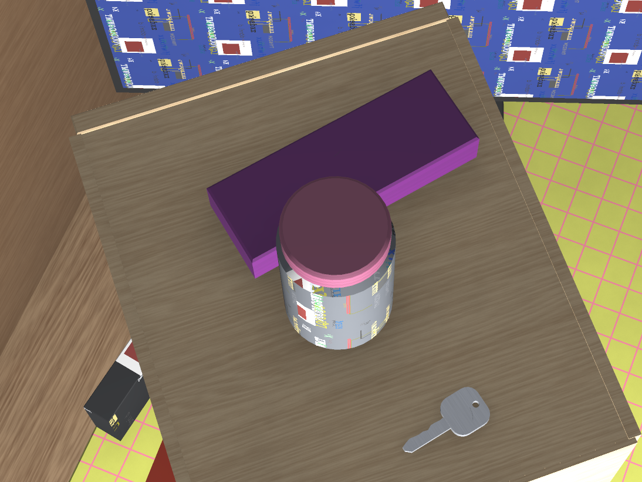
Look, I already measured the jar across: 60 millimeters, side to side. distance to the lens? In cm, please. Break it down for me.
Physical span = 6.0 cm, as given
Opposite edges: (279, 267), (394, 258)
Span in pixels = √((394 − 279)² + (267 − 258)²) = 115 px
Focal length ≈ 1440 px
Distance from the camera = focal length × physical span / span in pixels = 1440 × 6.0 / 115 = 75.1 cm
